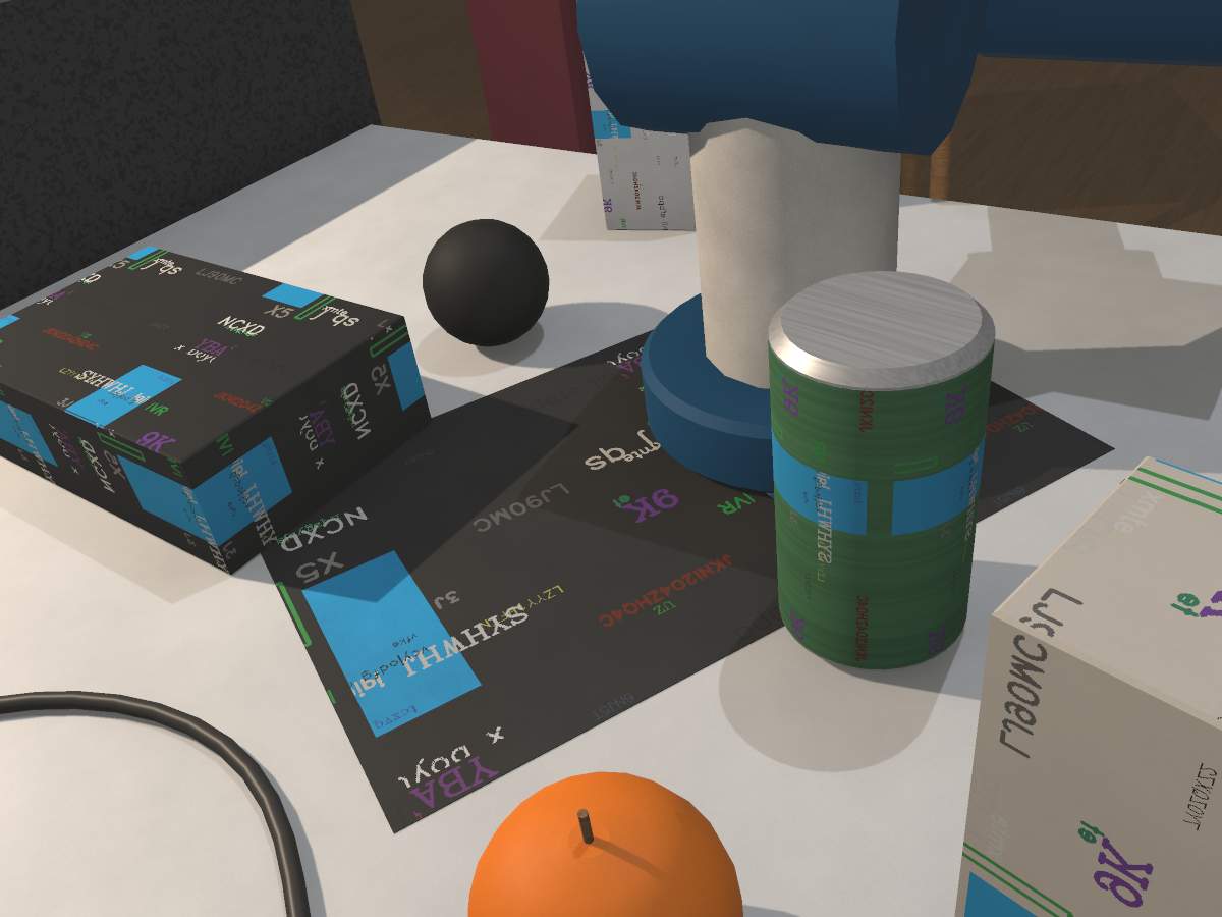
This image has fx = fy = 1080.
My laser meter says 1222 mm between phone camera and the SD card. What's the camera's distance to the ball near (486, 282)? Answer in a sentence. The range from the camera to the ball near (486, 282) is 538 mm.
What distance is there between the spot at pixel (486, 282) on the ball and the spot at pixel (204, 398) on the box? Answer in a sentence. The spot at pixel (486, 282) on the ball and the spot at pixel (204, 398) on the box are 151 mm apart.
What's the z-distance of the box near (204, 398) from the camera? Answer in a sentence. The distance from the camera to the box near (204, 398) is 454 mm.
